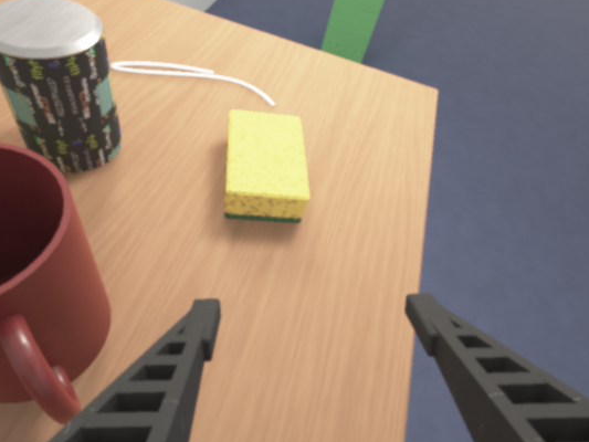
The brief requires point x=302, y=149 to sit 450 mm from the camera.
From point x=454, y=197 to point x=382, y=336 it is 1320 mm.
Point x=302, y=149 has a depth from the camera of 342 mm.
